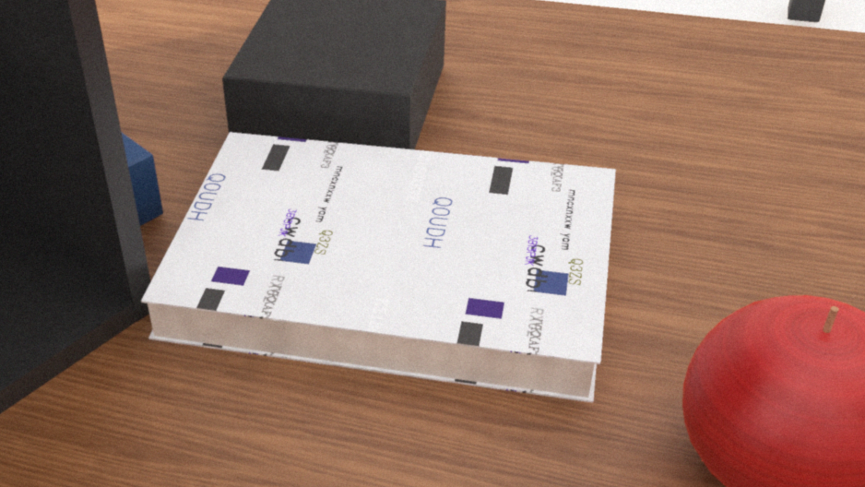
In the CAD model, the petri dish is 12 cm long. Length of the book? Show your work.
Depth ~ 49.7 cm
Endpoints: (181, 225), (606, 286)
Apparent span = sqrt((606 - 181)**2 + (286 - 225)**2) = 429 px
Focal length ~ 1090 px
Physical span = depth * apparent span / focal length = 49.7 * 429 / 1090 = 19.6 cm
